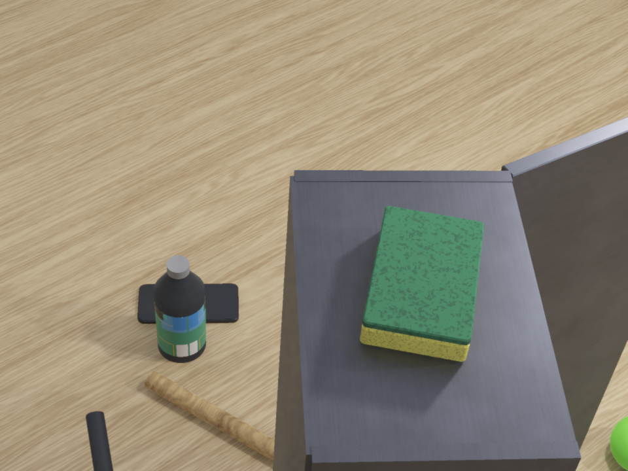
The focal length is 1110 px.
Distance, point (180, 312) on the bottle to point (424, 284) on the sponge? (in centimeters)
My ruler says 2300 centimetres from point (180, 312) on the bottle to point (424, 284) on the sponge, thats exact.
That 2300 centimetres doesn't fit this picture. I'd estimate 76.1 centimetres.

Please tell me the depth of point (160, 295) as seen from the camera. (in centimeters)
147 centimetres.

